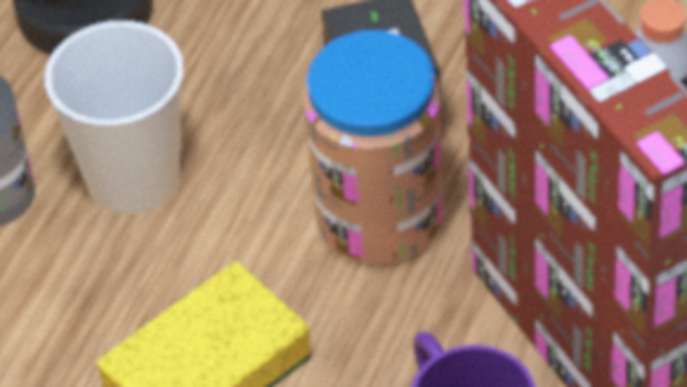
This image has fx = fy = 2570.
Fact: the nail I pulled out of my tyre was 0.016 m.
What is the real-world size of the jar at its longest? Roughly 0.16 m.
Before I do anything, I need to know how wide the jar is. Around 0.08 m, I'd say.
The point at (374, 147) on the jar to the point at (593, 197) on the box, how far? The distance is about 0.2 m.
